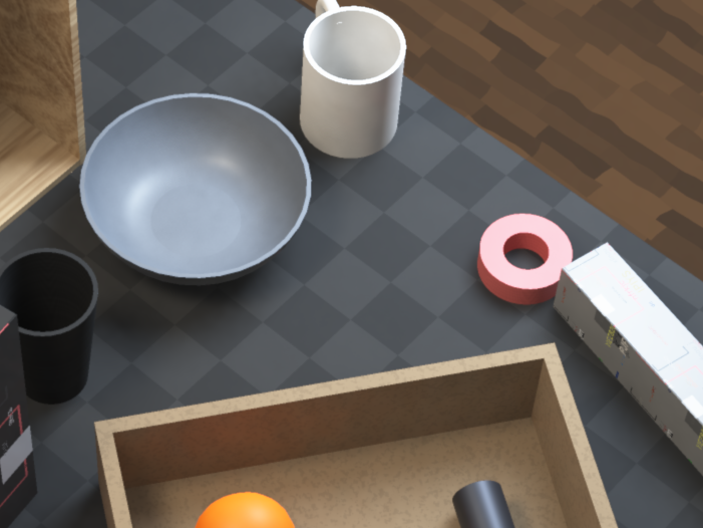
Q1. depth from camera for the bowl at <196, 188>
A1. 1.66 m.

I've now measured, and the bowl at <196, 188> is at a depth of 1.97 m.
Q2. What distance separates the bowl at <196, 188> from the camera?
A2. 1.97 m.

